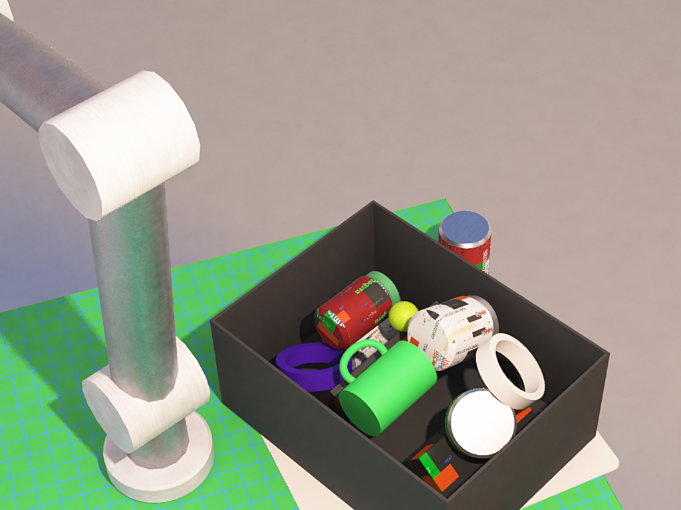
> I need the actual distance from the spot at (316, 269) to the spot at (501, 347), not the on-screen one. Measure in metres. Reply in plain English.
Estimated: 0.29 metres.
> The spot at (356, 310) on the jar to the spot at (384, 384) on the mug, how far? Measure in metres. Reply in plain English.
They're about 0.14 metres apart.
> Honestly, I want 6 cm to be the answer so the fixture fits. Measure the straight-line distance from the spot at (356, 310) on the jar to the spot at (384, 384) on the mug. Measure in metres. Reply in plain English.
Roughly 0.14 metres.
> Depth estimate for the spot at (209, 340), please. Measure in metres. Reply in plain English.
About 1.94 metres.
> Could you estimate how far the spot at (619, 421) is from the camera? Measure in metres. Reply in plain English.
It's roughly 2.77 metres from the lens.
